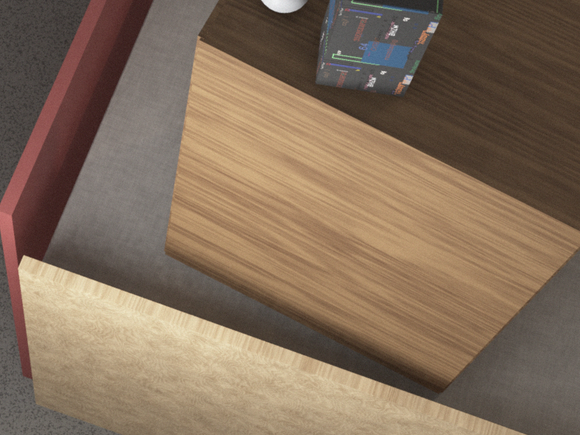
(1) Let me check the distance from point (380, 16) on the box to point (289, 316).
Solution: Roughly 81 cm in a straight line.
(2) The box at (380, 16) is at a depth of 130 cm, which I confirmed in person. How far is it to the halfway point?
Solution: That would be 65 cm.
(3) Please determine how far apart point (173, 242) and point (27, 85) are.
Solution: I get 97 cm.
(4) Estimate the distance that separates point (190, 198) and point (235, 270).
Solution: Straight line: 19 cm.
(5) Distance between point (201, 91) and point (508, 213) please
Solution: Straight line: 36 cm.
